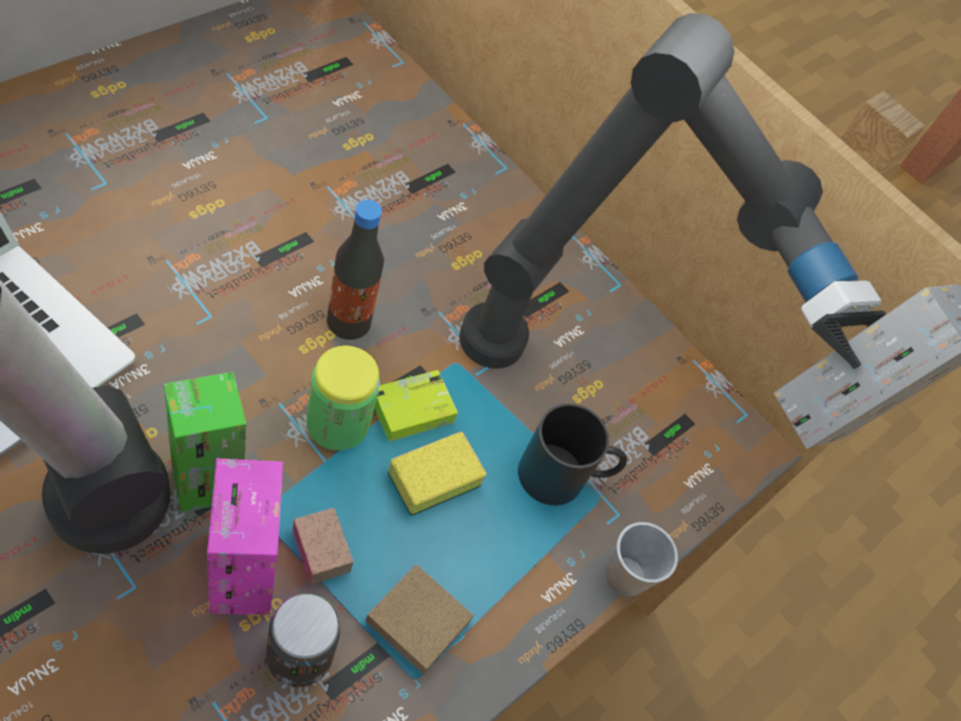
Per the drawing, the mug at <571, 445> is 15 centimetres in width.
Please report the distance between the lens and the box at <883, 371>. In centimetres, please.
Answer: Roughly 119.3 centimetres
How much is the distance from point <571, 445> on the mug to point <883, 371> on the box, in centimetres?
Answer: Roughly 49.5 centimetres
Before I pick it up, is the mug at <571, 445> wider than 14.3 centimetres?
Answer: Yep
